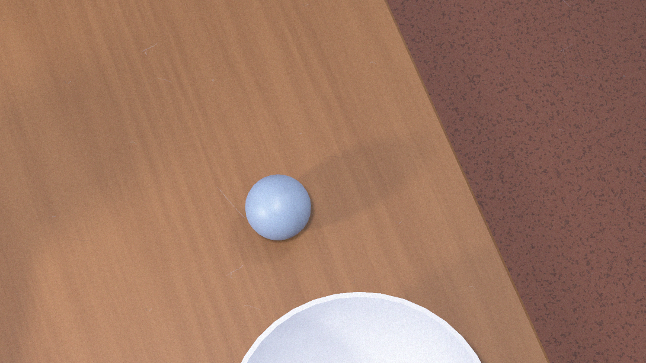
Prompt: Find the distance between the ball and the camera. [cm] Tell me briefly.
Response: I'd say 83.6 cm.

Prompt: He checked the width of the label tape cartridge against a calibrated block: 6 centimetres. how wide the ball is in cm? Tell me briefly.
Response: That'd be about 3.9 cm.

